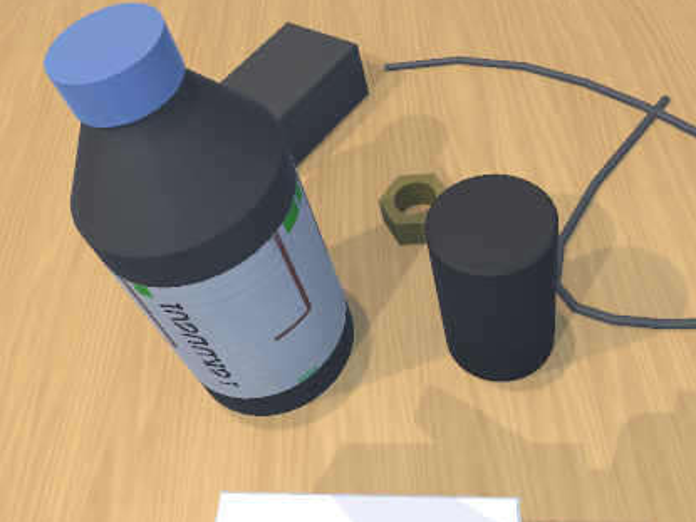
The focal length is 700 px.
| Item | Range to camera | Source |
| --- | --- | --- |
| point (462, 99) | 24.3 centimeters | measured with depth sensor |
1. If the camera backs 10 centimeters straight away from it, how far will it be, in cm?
Going by the figure you gave, it's 34.3 centimeters.
